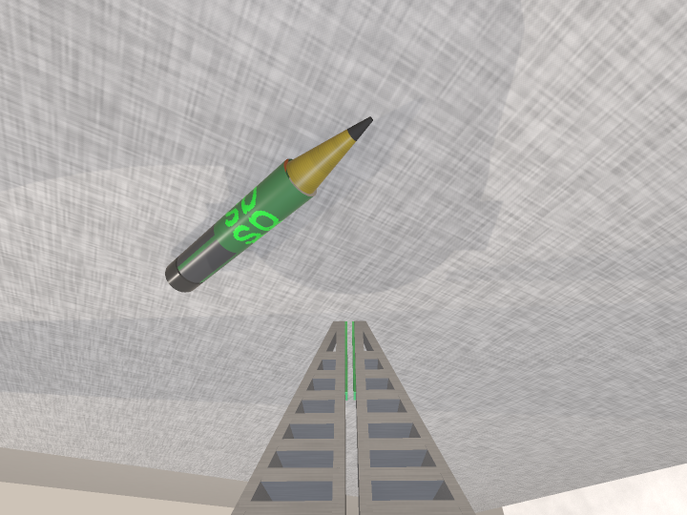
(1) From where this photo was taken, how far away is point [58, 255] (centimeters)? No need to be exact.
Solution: about 14 centimeters
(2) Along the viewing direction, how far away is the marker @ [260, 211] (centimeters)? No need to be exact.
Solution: about 11 centimeters
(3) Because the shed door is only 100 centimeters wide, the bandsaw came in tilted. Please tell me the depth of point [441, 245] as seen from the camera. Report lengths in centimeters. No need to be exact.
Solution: about 14 centimeters
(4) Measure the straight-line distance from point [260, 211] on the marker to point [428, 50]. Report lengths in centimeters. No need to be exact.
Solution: about 6 centimeters
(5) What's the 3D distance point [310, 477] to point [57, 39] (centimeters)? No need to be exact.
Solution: about 13 centimeters
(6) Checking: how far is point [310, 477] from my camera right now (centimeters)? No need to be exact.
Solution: about 9 centimeters
